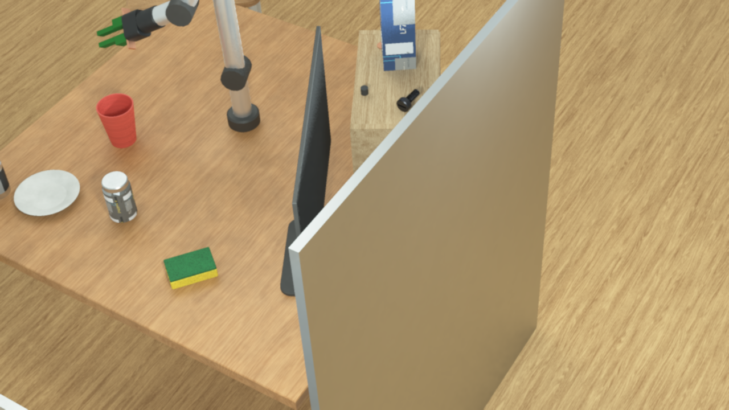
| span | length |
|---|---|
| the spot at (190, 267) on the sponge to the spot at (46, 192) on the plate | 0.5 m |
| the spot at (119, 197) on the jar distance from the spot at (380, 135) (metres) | 0.7 |
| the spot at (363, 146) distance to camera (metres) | 2.7 |
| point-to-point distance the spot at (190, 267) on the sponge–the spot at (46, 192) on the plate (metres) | 0.5 |
